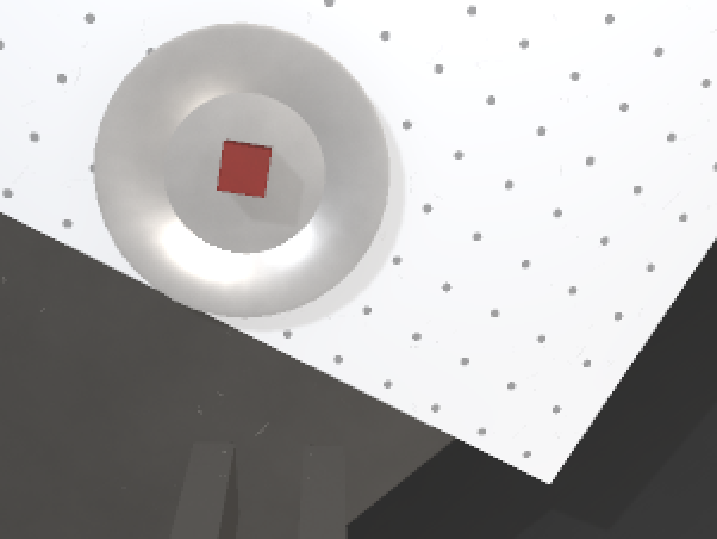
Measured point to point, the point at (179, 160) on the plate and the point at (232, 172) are 42 mm apart.
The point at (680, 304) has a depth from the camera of 867 mm.
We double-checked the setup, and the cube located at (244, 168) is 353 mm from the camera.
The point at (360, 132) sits 374 mm from the camera.
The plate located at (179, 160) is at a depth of 373 mm.
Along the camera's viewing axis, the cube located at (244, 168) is 353 mm out.
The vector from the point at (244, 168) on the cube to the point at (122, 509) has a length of 249 mm.
